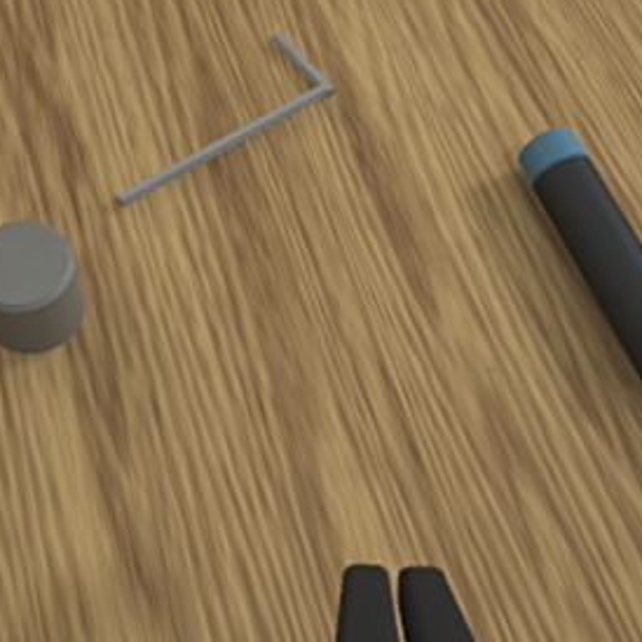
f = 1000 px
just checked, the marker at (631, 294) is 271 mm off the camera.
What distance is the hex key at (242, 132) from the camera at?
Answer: Roughly 301 mm.
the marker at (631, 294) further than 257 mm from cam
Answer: Yep.
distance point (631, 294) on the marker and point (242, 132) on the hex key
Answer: Roughly 122 mm.
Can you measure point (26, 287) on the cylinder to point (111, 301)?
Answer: Roughly 33 mm.
